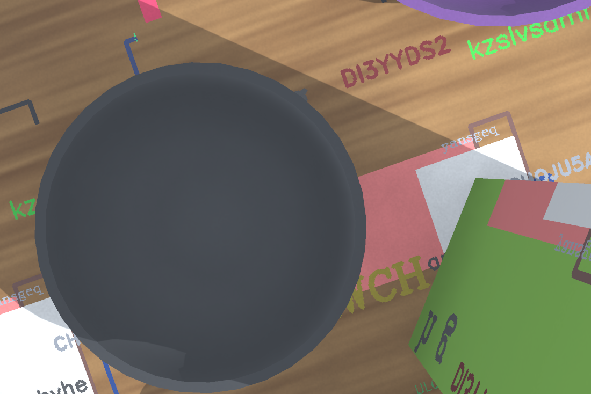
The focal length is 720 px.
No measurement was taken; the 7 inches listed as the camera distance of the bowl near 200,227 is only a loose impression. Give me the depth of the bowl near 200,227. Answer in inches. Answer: 9 inches
